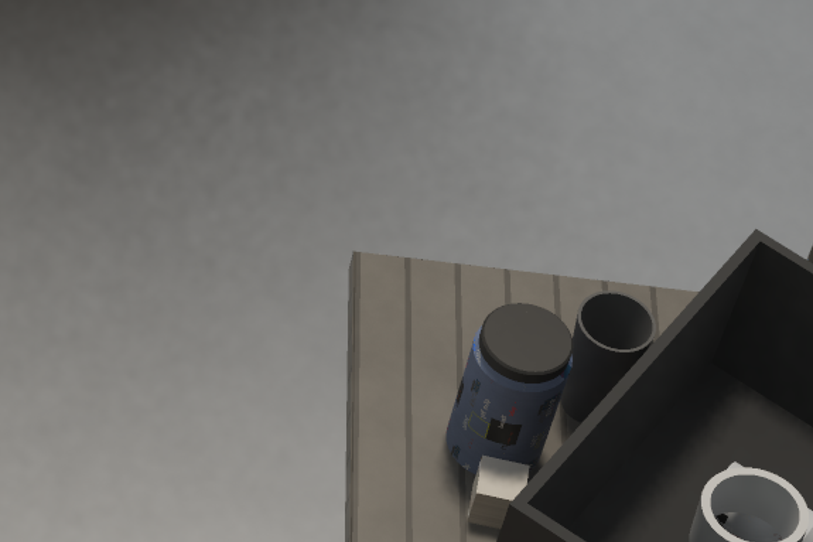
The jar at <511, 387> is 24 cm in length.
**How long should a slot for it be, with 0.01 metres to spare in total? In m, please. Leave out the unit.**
0.25

